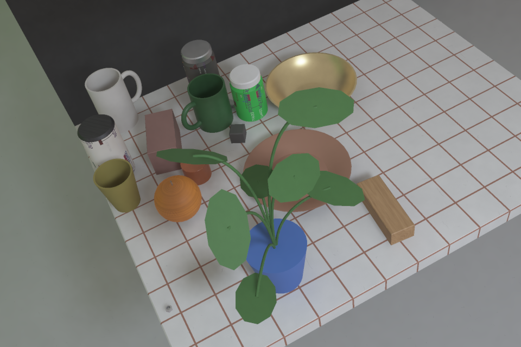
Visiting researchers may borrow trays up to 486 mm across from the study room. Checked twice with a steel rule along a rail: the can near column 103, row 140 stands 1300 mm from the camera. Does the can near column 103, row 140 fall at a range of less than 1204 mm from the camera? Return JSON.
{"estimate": false}
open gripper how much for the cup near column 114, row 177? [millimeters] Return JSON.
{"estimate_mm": 81}
